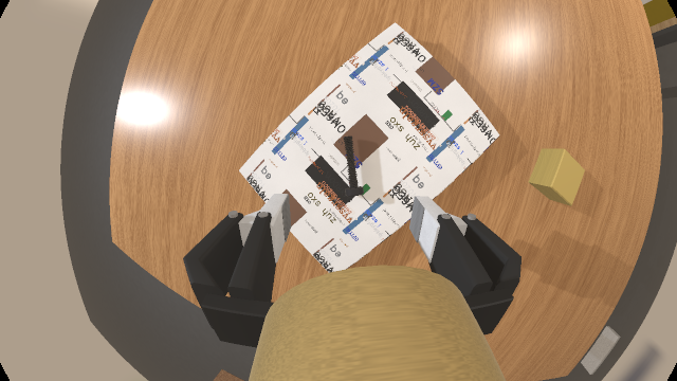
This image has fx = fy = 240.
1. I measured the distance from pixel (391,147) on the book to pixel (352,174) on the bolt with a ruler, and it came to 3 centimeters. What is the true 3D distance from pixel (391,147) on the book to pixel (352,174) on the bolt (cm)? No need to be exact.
3 centimeters, going by the figure you gave.
